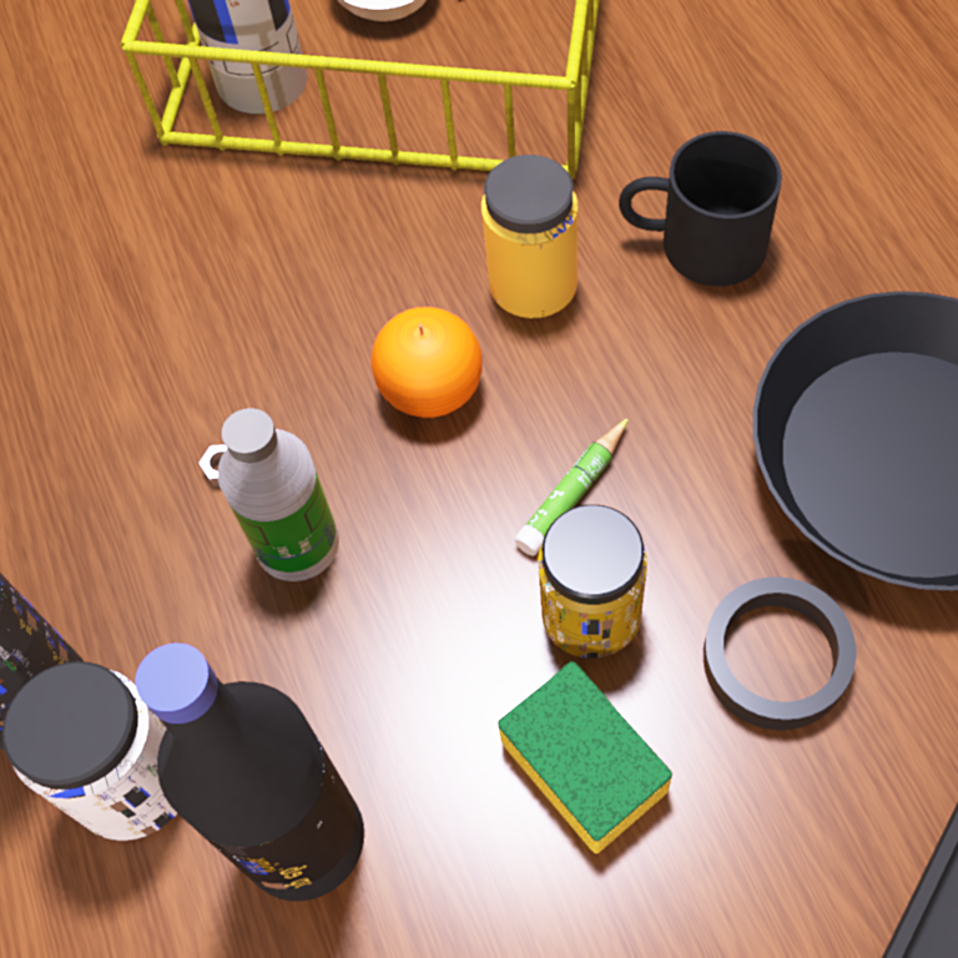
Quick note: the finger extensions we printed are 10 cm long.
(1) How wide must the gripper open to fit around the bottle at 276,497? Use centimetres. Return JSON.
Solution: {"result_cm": 5.6}
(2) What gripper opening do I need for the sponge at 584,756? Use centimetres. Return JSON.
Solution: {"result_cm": 6.7}
